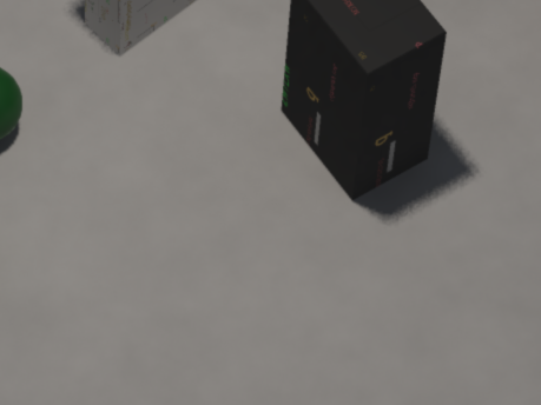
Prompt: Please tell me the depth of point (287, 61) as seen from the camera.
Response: Approximately 2.66 m.

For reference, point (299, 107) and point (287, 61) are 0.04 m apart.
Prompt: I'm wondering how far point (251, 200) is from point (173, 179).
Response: Approximately 0.06 m.

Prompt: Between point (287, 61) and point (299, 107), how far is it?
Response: 0.04 m.

